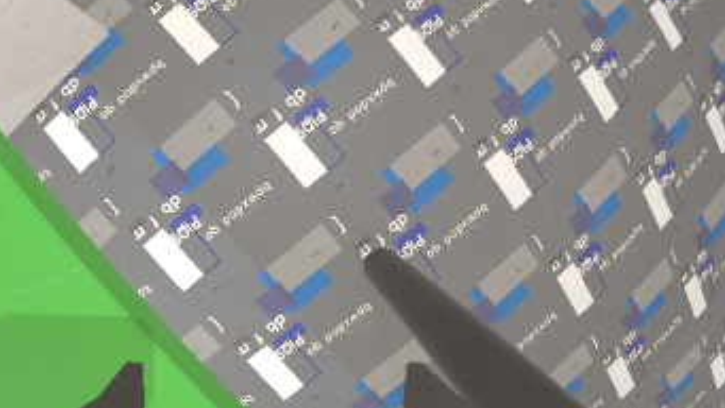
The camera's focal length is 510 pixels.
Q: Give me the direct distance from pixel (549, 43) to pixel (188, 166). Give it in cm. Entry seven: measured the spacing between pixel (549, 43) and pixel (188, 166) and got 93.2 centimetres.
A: 93.2 centimetres.
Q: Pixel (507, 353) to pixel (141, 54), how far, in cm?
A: 94.8 centimetres.
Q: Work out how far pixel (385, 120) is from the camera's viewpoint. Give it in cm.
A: 114.8 centimetres.
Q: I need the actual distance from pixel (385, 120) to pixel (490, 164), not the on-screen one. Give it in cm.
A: 27.5 centimetres.
